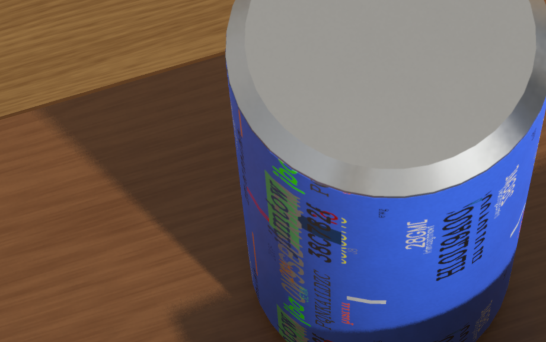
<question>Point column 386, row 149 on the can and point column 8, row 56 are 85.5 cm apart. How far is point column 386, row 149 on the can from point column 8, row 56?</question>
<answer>85.5 cm.</answer>
